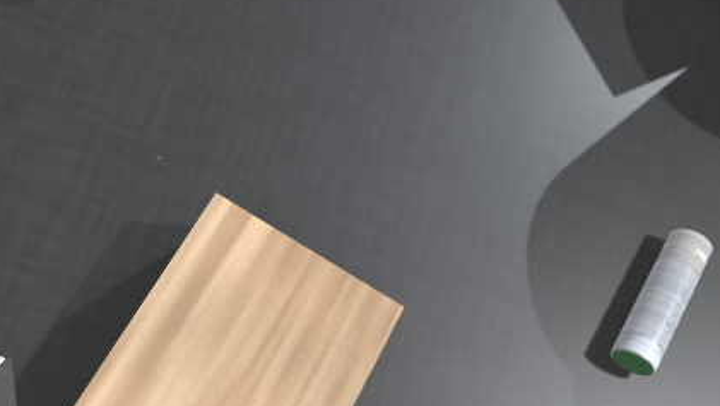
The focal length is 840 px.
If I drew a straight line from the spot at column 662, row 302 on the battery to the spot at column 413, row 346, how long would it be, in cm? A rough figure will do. 8 centimeters
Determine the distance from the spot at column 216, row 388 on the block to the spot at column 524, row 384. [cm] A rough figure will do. 10 centimeters
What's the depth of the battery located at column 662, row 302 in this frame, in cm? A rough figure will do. 27 centimeters
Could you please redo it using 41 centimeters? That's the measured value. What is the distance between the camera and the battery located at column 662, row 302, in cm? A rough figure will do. 41 centimeters
